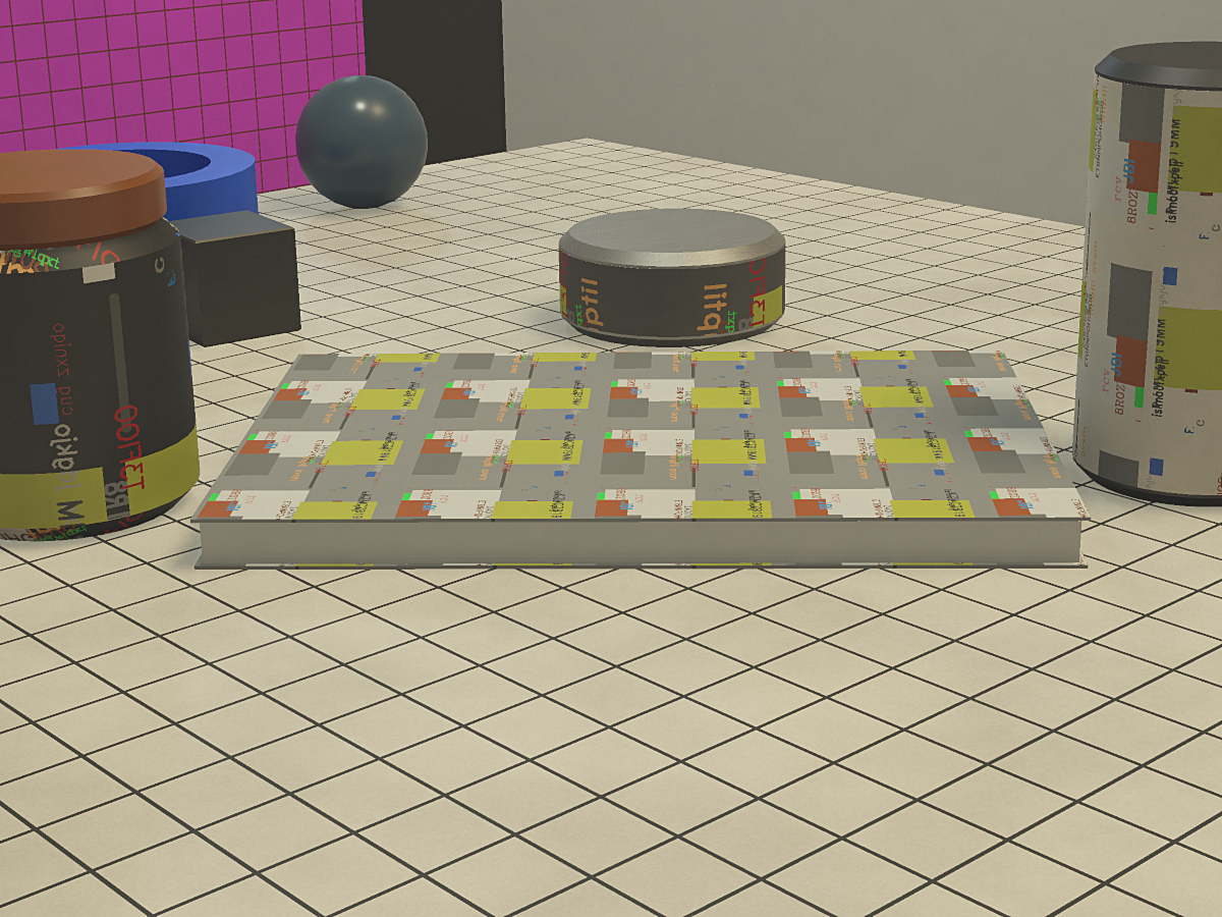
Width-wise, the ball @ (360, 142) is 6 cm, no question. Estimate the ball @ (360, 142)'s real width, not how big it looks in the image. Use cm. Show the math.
Real size ≈ 6.0 cm (given)
There's nothing to calculate: the width is 6.0 cm.
